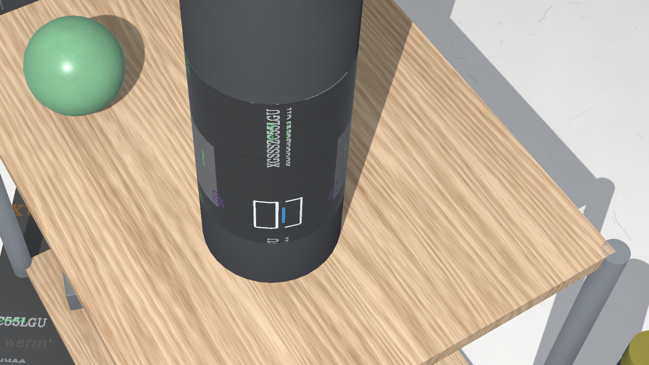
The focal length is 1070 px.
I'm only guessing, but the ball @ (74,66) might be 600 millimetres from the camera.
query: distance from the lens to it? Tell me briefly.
579 millimetres, roughly.
